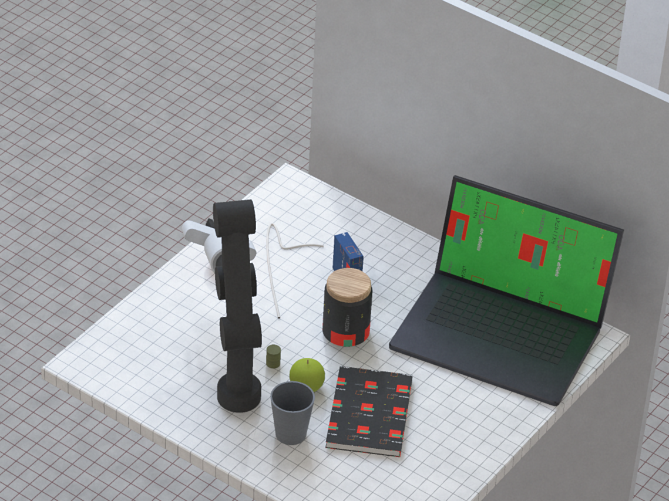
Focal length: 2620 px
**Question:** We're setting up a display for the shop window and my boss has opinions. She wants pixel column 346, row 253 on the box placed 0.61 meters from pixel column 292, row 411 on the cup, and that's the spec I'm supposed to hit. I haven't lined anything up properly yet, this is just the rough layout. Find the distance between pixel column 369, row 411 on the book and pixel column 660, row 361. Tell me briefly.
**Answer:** That's roughly 1.63 meters.

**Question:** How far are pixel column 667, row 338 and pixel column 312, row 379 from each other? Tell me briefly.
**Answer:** About 1.73 meters apart.

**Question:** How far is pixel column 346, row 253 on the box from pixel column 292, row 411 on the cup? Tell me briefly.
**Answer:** The distance is about 0.44 meters.

